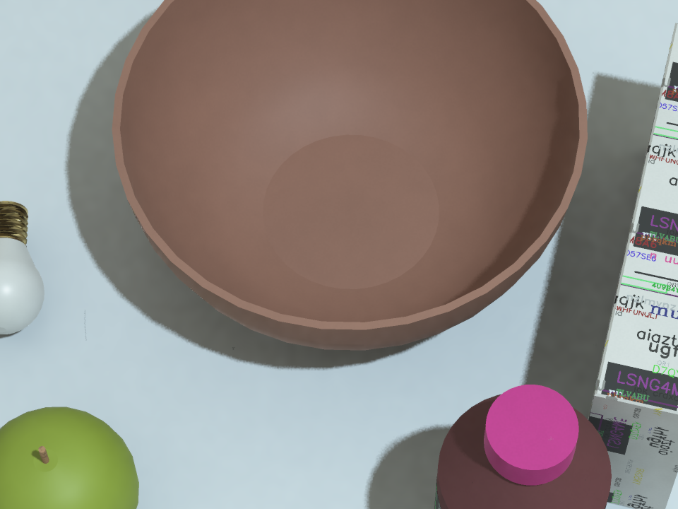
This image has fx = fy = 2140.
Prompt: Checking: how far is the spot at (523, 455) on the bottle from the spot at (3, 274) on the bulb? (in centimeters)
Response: 23.8 centimetres

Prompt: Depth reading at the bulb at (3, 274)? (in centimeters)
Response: 82.1 centimetres

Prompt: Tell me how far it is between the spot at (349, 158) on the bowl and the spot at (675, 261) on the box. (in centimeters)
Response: 17.3 centimetres

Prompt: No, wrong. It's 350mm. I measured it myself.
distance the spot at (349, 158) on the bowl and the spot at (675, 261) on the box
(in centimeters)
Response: 35 centimetres

